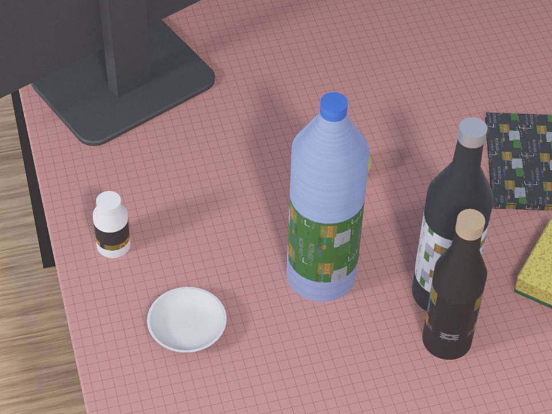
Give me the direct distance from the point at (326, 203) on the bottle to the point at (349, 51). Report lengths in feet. 1.6
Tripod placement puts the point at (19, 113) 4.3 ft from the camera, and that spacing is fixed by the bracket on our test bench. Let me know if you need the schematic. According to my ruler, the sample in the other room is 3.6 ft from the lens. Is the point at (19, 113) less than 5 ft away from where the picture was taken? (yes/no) Yes
